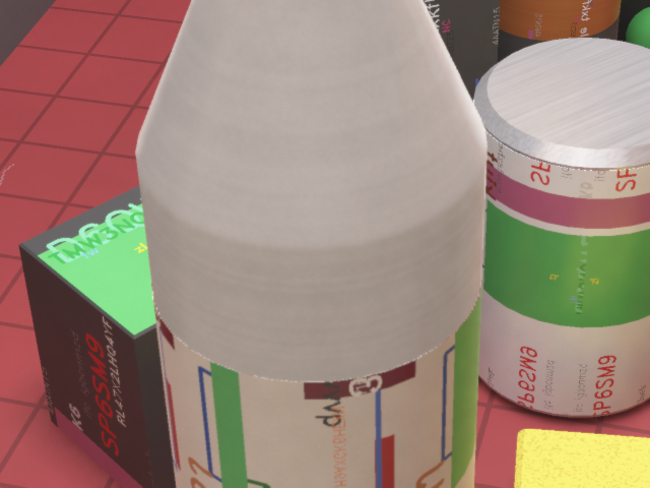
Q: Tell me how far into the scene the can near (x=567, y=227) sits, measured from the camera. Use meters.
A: Around 0.485 meters.
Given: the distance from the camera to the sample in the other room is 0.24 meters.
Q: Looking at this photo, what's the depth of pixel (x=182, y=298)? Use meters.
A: Around 0.336 meters.
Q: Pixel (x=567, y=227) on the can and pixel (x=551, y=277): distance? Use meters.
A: Around 0.021 meters.
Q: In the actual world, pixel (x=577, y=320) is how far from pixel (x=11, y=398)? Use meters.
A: Around 0.199 meters.
